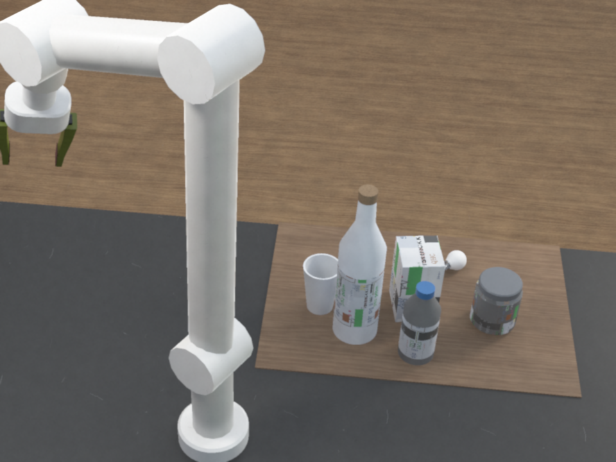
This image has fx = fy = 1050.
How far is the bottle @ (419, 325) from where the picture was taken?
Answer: 1687 mm
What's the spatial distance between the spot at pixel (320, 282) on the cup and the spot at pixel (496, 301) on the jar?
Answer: 295 mm
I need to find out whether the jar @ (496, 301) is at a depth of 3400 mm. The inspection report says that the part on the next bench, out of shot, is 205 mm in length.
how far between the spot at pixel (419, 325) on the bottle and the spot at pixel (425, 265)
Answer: 110 mm
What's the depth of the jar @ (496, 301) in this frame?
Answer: 1756 mm
